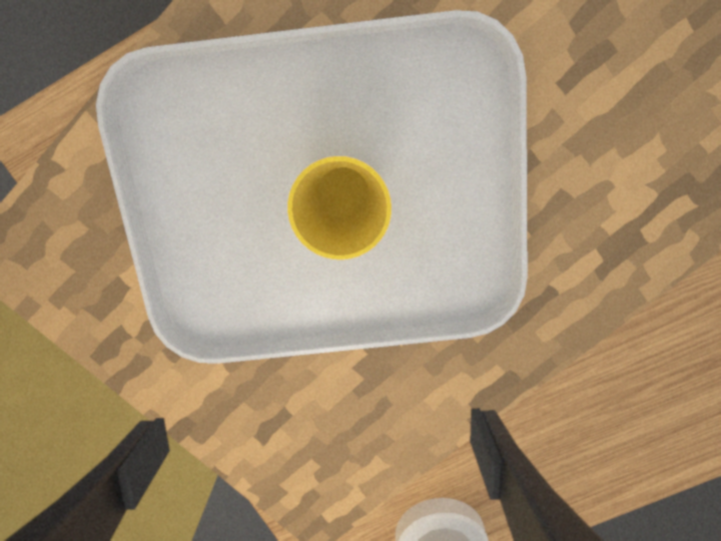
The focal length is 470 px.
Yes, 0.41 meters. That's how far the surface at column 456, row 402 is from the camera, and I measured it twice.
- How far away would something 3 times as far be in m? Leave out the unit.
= 1.23
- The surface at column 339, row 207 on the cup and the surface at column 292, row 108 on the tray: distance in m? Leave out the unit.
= 0.078
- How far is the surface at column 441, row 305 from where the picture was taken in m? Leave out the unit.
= 0.38
